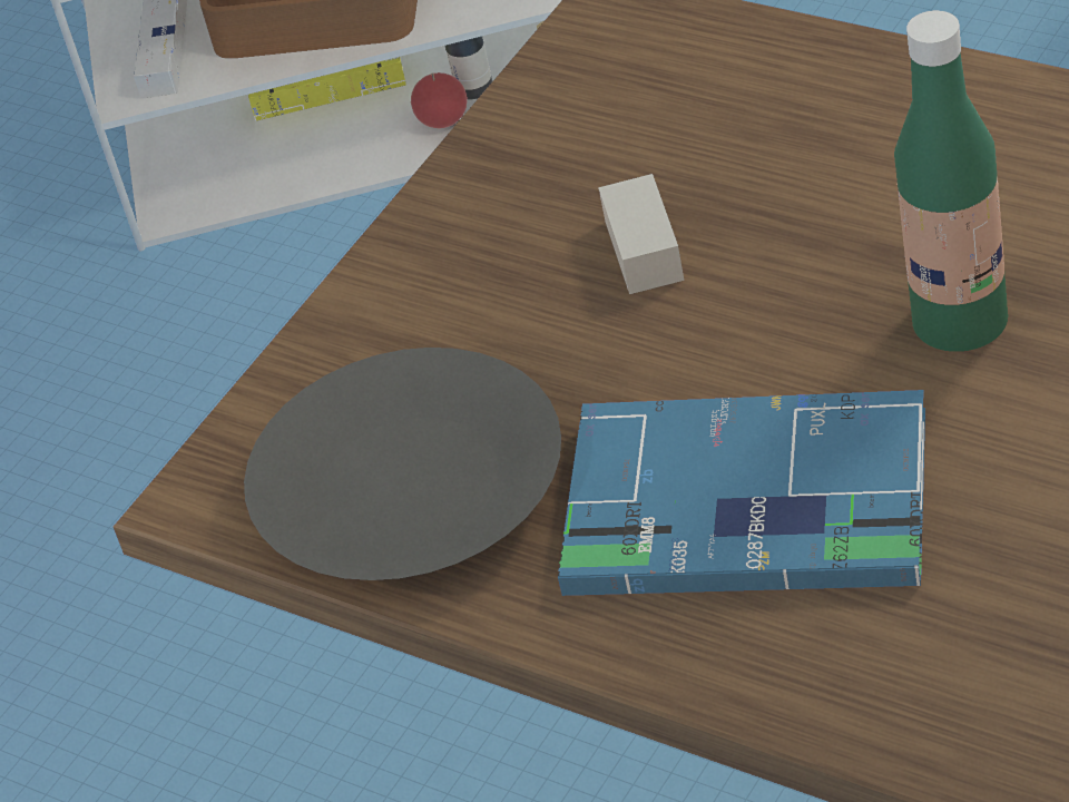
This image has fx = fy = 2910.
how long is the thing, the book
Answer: approximately 0.7 feet
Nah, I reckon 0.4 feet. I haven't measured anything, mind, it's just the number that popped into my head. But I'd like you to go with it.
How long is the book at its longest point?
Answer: approximately 0.7 feet
